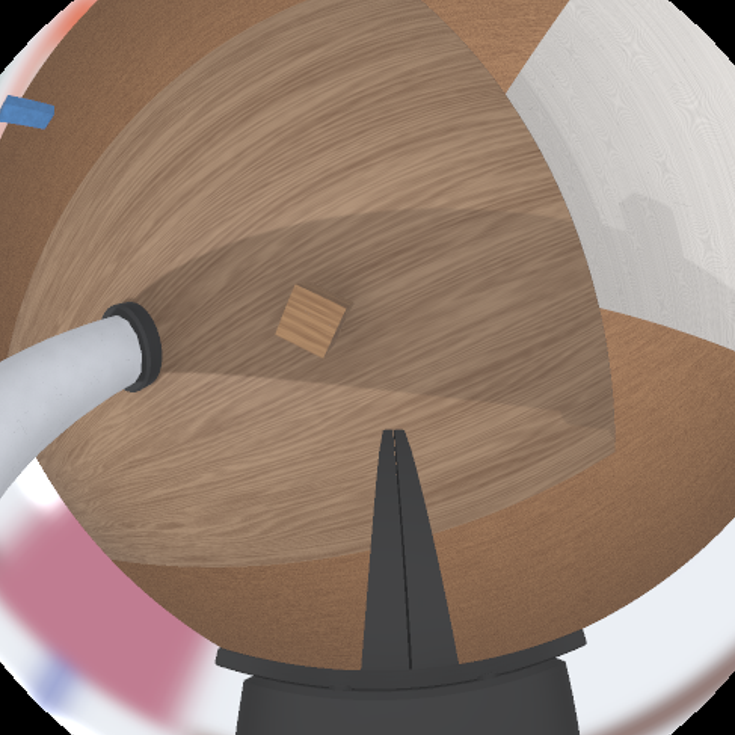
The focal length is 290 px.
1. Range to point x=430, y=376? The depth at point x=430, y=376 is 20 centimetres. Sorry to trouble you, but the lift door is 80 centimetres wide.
20 centimetres
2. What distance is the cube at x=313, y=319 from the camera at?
16 centimetres
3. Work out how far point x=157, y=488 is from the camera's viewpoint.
27 centimetres
